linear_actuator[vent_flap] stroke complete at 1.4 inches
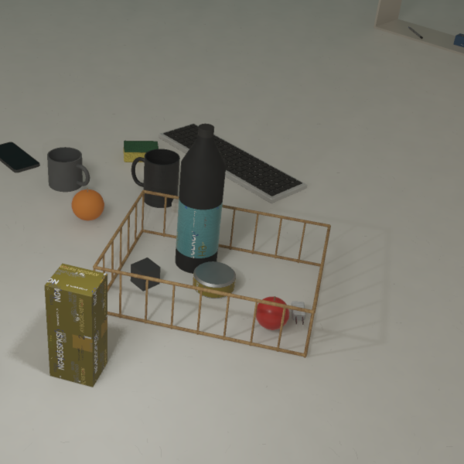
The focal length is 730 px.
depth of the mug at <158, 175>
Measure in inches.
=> 65.4 inches.
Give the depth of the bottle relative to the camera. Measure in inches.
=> 55.4 inches.
